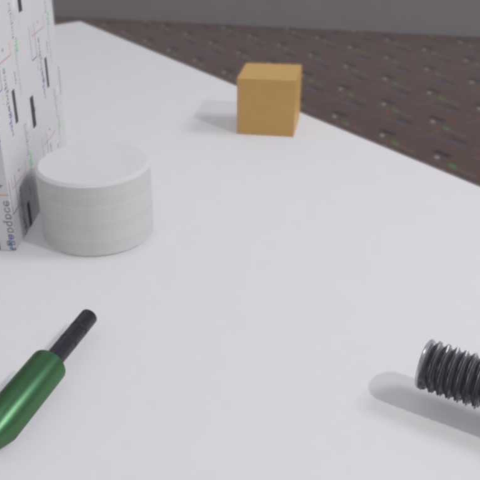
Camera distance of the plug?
22.3 centimeters
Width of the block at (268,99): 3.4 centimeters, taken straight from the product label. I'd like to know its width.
3.4 centimeters
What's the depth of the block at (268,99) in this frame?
41.1 centimeters
